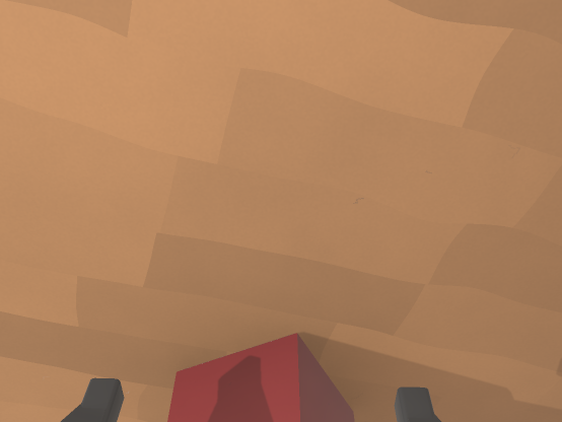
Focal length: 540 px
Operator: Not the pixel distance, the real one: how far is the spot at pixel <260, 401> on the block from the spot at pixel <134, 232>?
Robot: Approx. 58 millimeters
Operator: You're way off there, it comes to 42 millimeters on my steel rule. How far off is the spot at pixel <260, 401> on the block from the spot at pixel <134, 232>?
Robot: 42 millimeters
